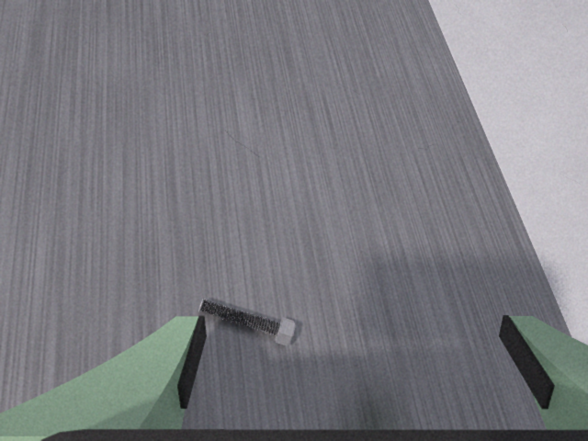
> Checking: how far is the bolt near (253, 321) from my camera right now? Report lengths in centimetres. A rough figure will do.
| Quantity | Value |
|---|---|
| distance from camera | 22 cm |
That's given as 22 cm.
